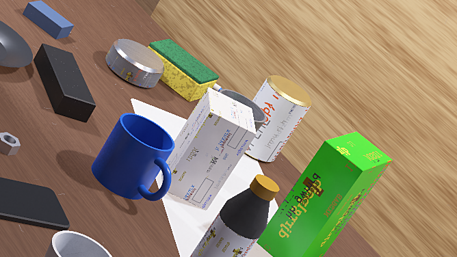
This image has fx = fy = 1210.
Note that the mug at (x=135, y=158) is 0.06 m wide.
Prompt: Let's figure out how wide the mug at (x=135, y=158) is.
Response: 0.06 m

